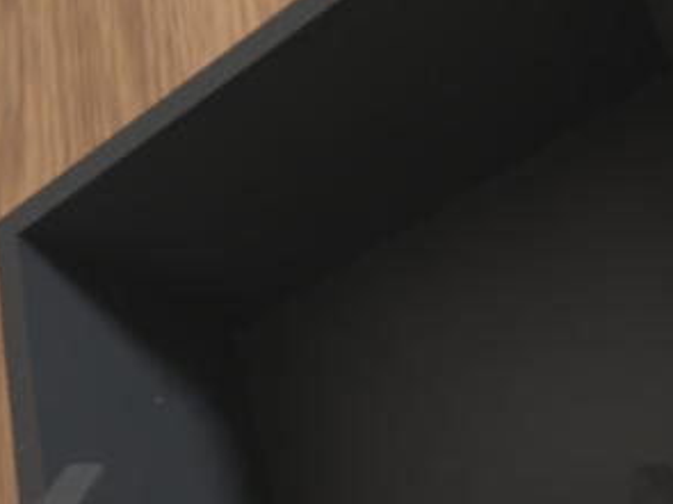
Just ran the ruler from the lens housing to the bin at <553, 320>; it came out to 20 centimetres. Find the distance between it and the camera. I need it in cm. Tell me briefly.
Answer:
Using the given value, 20 centimetres.
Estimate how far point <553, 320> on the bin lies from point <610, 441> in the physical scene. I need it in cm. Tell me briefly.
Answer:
3.1 centimetres
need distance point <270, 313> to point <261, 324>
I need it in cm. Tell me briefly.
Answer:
0.4 centimetres
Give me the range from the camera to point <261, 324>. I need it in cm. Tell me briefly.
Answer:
It's 24.6 centimetres away.
